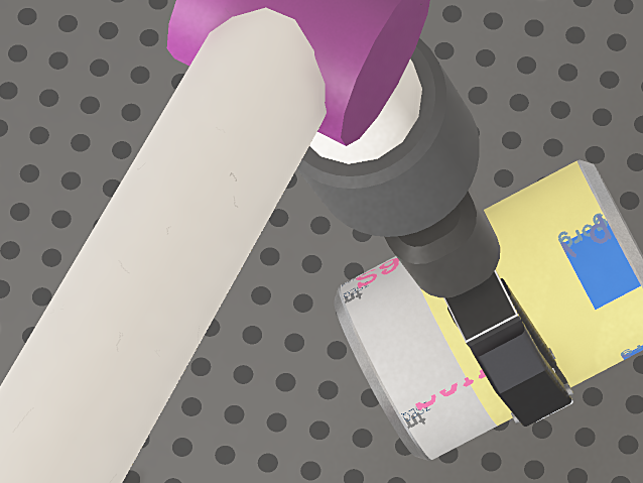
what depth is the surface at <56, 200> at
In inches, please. 69.8 in.
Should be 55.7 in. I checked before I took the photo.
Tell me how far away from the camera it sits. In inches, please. 55.7 in.
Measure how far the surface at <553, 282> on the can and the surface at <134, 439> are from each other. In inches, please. 11.3 in.
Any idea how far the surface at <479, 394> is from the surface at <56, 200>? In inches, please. 14.5 in.
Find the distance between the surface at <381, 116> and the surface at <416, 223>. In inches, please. 2.2 in.
